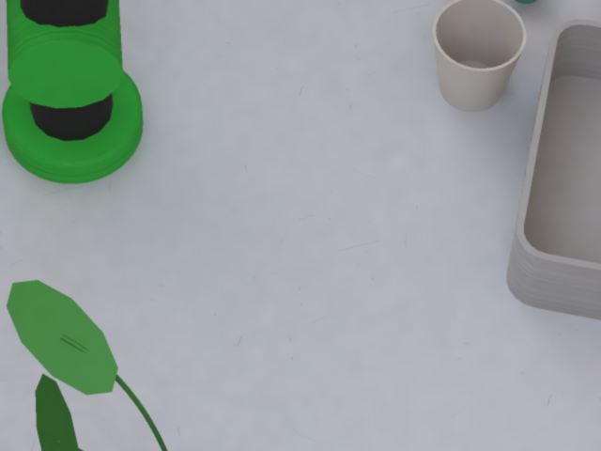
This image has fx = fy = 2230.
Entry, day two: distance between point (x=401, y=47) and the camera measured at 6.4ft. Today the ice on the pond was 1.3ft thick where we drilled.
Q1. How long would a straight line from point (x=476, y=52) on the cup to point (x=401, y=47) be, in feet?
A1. 0.2

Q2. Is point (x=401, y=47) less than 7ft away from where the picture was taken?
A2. Yes.

